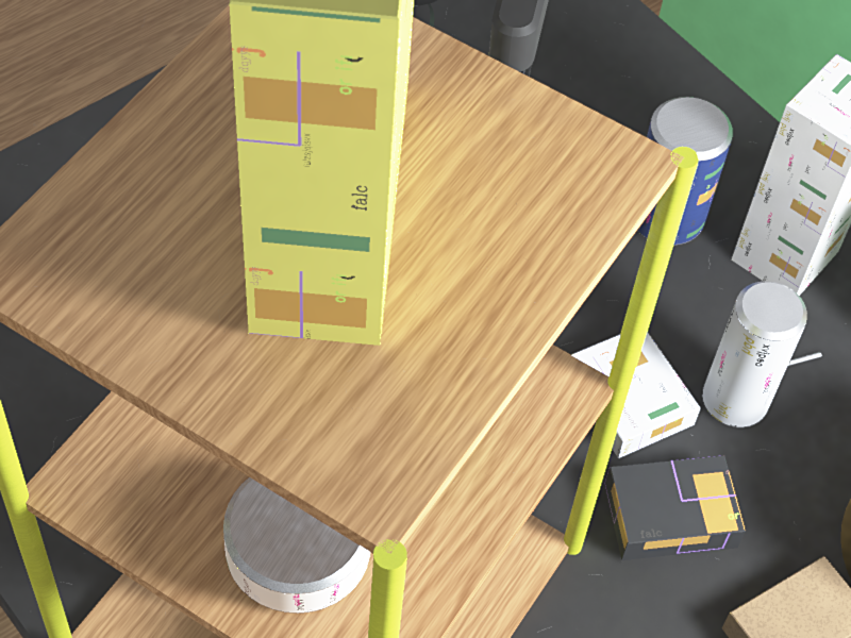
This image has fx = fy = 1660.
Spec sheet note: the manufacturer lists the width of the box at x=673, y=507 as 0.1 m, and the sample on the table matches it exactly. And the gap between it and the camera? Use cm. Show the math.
Physical span = 10.0 cm (your figure)
Opposite edges: (612, 514), (736, 500)
Apparent span = √((736 - 612)² + (514 - 500)²) = 125 px
Distance = focal length · physical span / apparent span = 1660 · 10.0 / 125 = 132.8 cm
